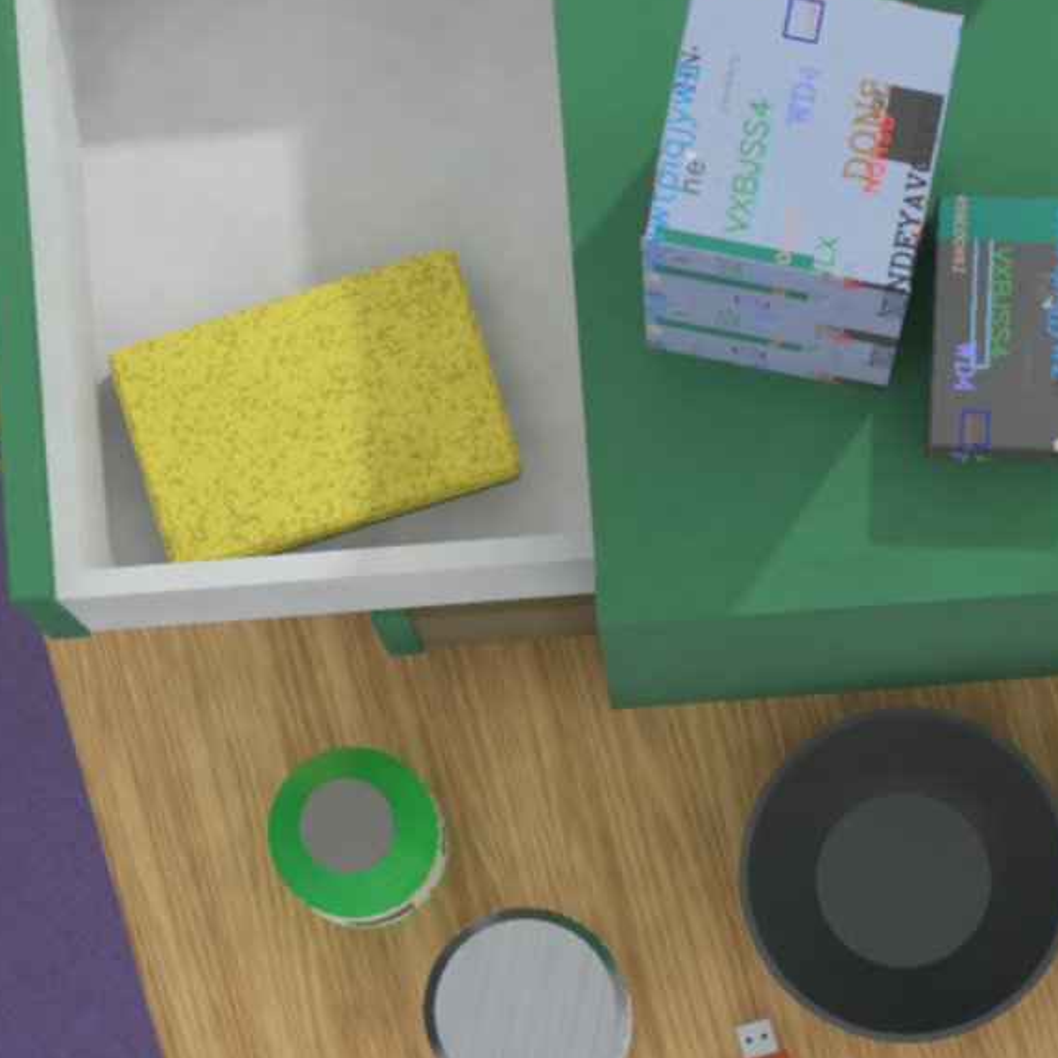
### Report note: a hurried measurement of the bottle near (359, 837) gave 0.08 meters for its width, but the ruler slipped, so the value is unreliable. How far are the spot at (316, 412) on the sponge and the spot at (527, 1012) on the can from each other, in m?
0.21 meters

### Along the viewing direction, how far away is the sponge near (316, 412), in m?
1.84 meters

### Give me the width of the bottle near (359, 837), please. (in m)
0.06 meters

